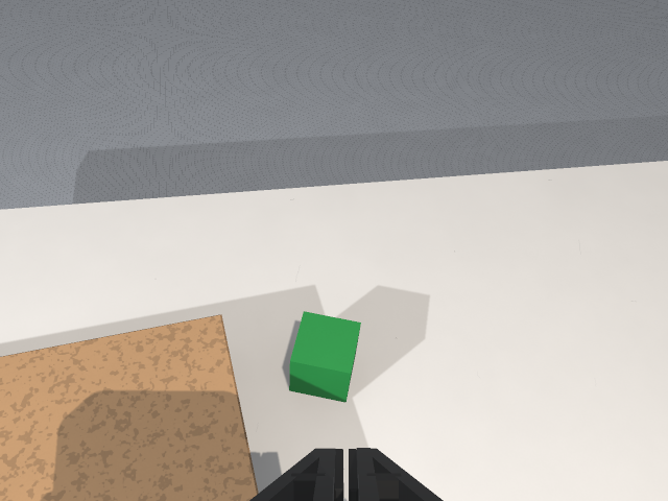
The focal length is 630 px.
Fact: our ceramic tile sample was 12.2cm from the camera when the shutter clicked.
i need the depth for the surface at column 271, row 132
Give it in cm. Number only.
188.1

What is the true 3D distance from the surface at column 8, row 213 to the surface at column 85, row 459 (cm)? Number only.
18.1

